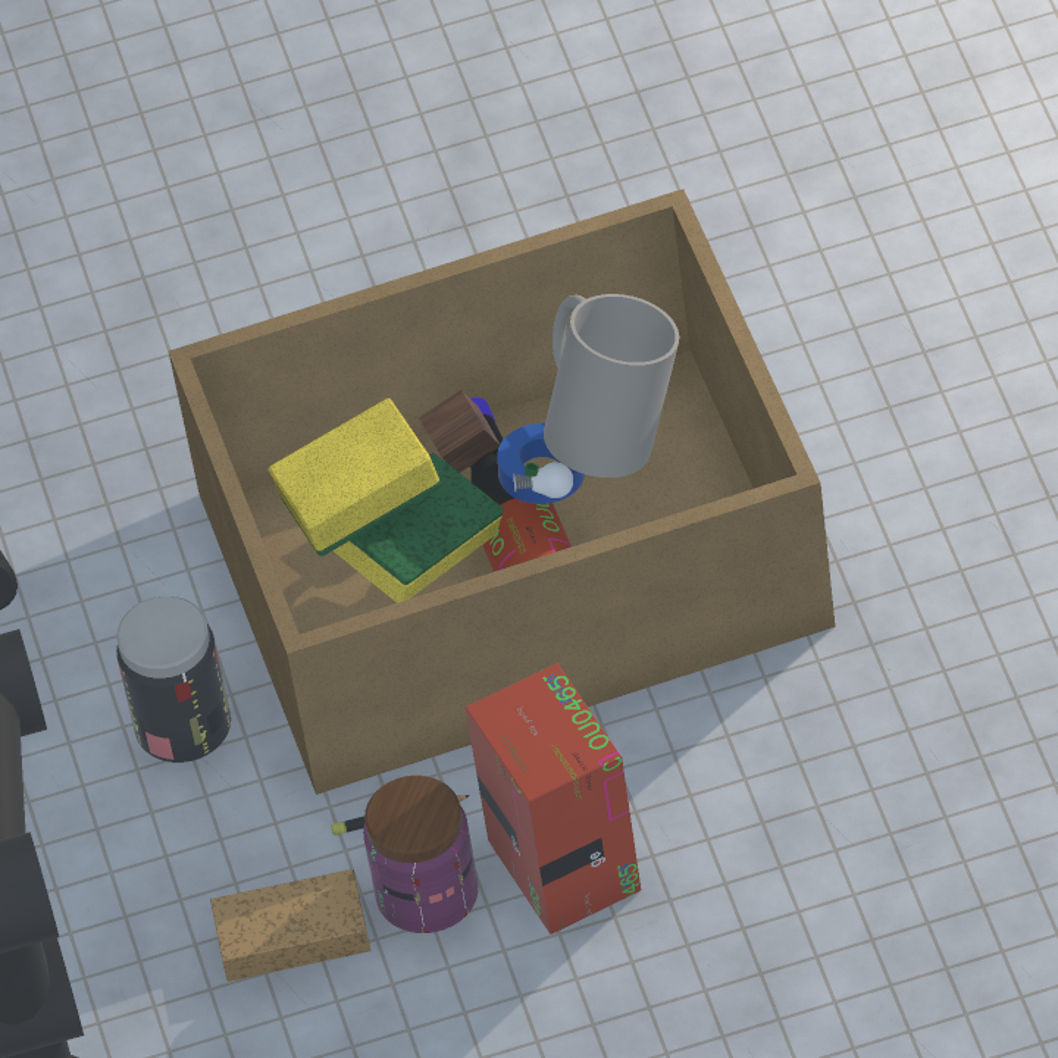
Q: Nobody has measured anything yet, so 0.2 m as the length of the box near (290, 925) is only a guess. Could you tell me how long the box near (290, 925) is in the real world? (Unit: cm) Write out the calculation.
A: Distance ≈ 491.0 cm
Opposite edges: (219, 940), (361, 910)
Size in pixels = sqrt((361 - 219)^2 + (940 - 910)^2) = 145 px
Focal length ≈ 6920 px
Real size = distance * size in pixels / focal length = 491.0 * 145 / 6920 = 10.3 cm
